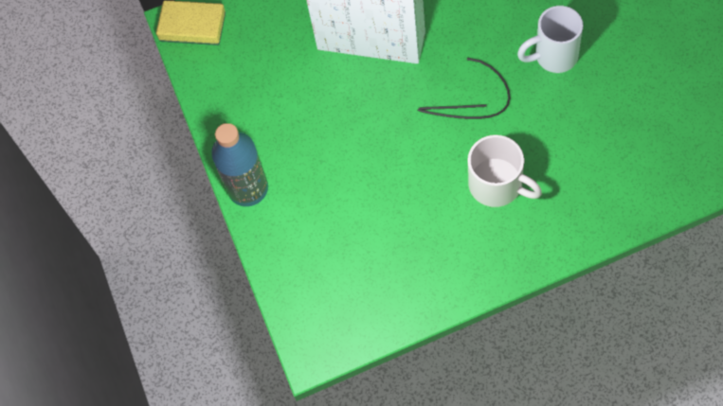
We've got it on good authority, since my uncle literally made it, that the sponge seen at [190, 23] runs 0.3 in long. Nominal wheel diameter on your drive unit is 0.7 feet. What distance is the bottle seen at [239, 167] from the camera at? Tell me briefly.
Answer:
Roughly 5.8 feet.
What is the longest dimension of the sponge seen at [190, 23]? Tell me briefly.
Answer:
I think there's been a mix-up: it looks like 0.3 feet, not 0.3 in.
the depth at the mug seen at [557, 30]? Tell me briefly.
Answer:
Looks like 6.6 feet.
